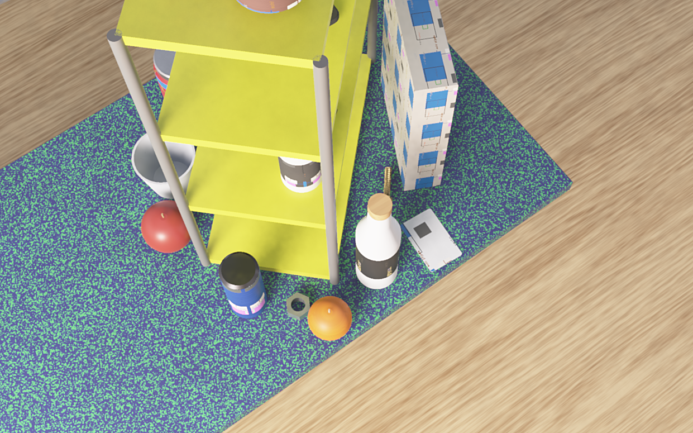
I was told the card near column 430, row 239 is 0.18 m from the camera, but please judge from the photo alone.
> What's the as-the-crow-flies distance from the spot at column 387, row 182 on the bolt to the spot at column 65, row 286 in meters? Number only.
0.492
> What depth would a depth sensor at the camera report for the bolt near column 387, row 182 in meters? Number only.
1.454
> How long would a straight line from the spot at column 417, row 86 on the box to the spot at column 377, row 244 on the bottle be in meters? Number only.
0.211
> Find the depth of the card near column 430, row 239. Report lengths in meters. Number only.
1.428
